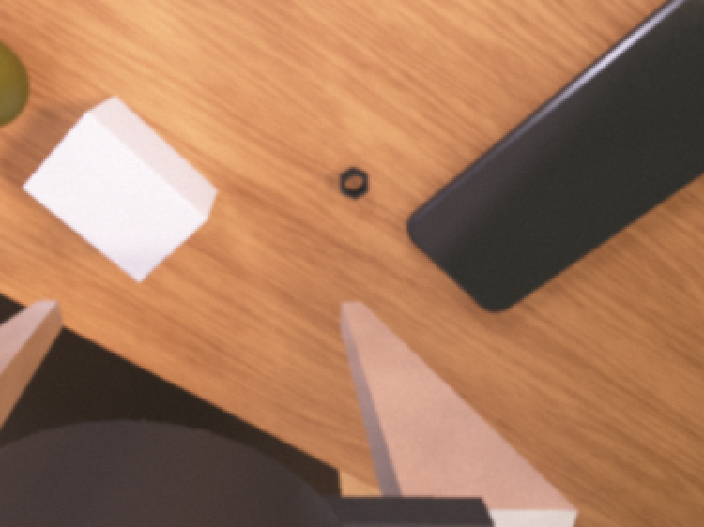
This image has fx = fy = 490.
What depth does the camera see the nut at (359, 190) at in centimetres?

23.2

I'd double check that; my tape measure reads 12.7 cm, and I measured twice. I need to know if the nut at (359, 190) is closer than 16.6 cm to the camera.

Yes

